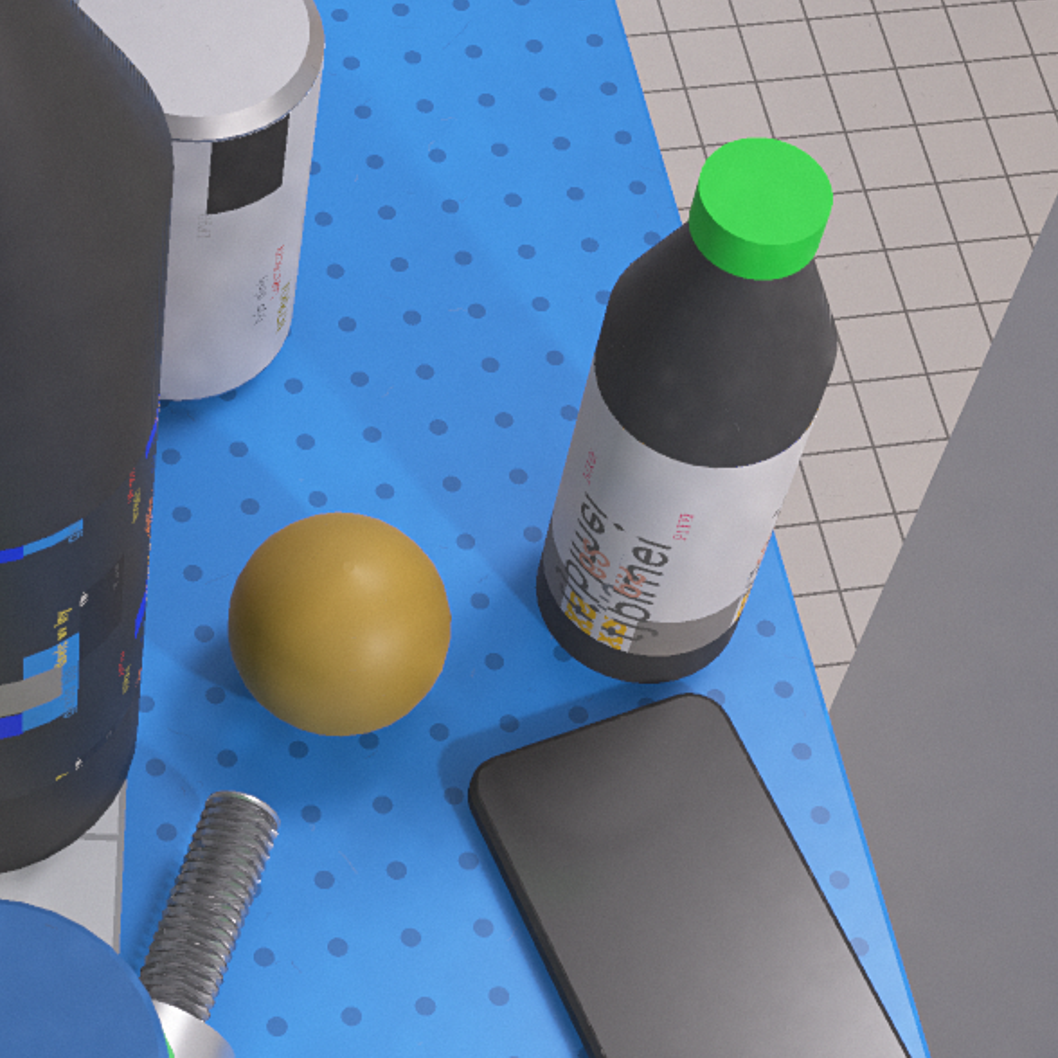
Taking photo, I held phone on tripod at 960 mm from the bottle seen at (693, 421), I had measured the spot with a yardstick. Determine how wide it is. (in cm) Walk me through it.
Distance ≈ 96.0 cm (as stated)
Edges: (586, 379), (807, 439)
Span in pixels = √((807 - 586)² + (439 - 379)²) = 229 px
Focal length ≈ 3220 px
Actual span = distance · span in pixels / focal length = 96.0 · 229 / 3220 = 6.8 cm
